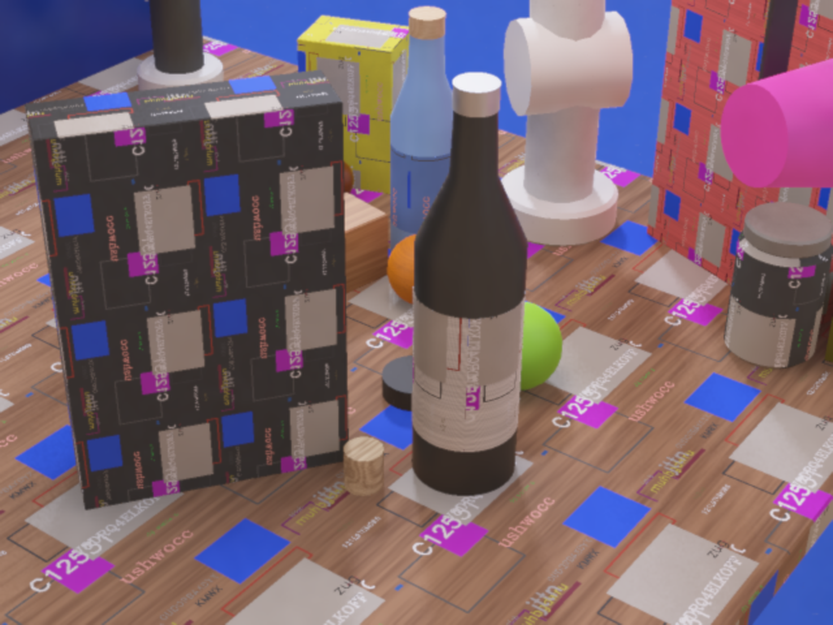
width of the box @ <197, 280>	19.3 cm.
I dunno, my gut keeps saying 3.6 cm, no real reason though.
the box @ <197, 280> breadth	19.3 cm.
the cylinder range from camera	103.6 cm.
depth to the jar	114.3 cm.
